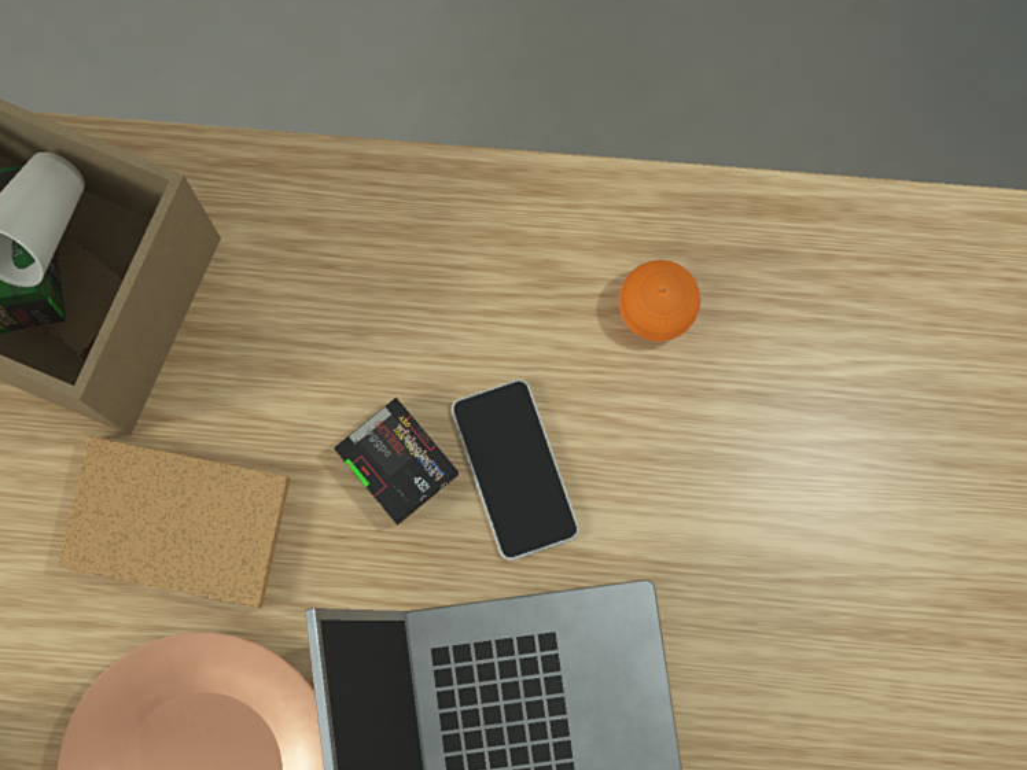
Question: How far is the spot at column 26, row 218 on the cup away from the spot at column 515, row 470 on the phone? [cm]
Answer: 46.3

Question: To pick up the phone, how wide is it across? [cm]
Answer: 7.3

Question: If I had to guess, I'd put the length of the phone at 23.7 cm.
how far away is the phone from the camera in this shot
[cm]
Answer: 133.1

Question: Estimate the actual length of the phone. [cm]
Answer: 15.2

